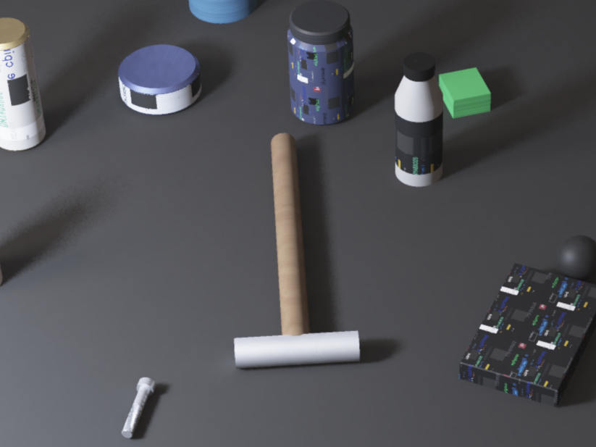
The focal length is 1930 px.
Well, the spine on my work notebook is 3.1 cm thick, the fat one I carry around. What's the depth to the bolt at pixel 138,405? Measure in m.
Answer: 1.67 m.
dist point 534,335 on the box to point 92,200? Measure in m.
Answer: 0.47 m.
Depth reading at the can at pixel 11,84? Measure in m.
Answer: 1.91 m.
